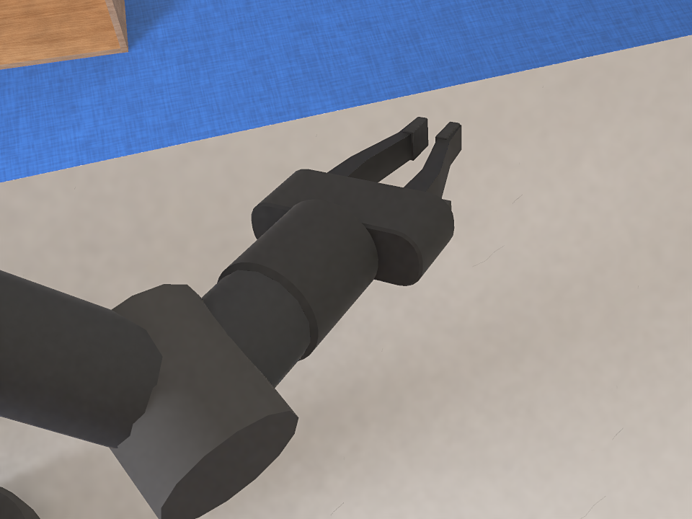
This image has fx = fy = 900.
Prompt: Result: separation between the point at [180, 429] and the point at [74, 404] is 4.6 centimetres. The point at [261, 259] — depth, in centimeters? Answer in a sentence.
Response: The z-distance from the camera to the point at [261, 259] is 47.2 centimetres.

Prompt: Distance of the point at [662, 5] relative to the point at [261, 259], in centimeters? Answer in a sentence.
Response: The Euclidean distance from the point at [261, 259] to the point at [662, 5] measures 187.4 centimetres.

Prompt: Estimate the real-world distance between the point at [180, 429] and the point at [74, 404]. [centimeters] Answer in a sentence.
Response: Taking depth into account, the point at [180, 429] and the point at [74, 404] are 4.6 centimetres apart.

